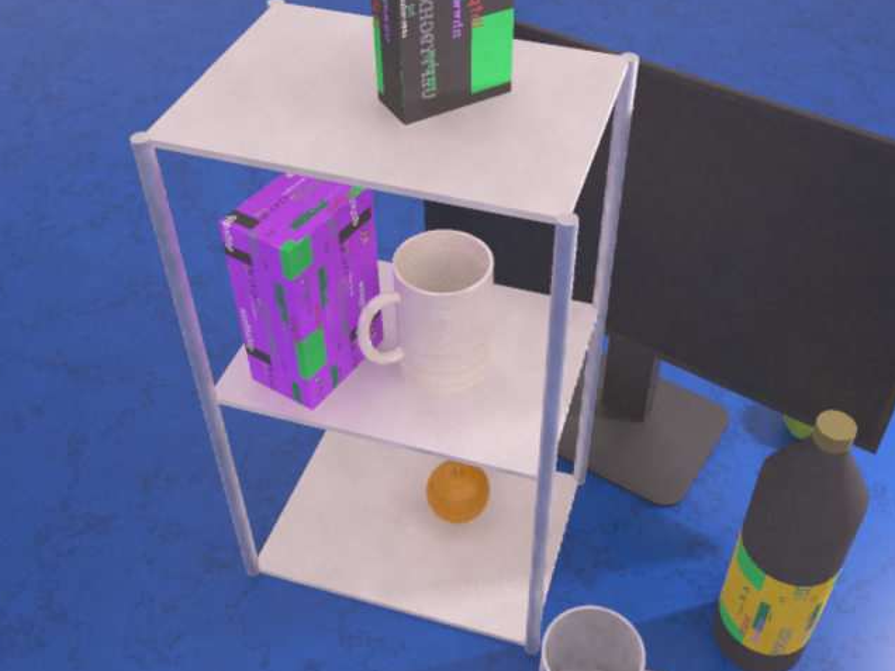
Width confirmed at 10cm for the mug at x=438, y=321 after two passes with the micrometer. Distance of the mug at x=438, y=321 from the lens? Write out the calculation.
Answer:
Physical size = 10.0 cm (as stated)
Edge pixels: (364, 309), (492, 312)
Size in pixels = √((492 - 364)² + (312 - 309)²) = 128 px
Focal length ≈ 1010 px
Distance = focal length × physical size / size in pixels = 1010 × 10.0 / 128 = 78.9 cm
